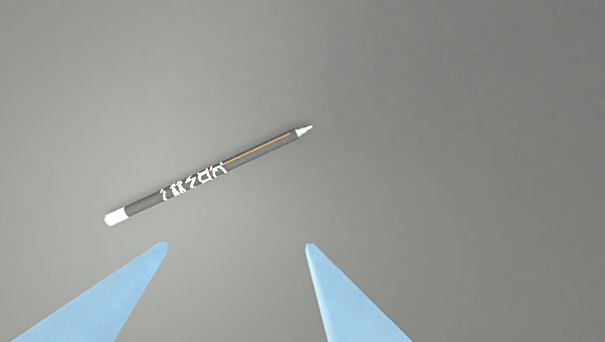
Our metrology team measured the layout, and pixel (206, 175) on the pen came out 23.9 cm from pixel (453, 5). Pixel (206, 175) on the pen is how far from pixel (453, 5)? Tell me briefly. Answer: 23.9 cm
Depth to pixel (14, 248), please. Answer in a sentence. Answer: It's 27.6 cm away.
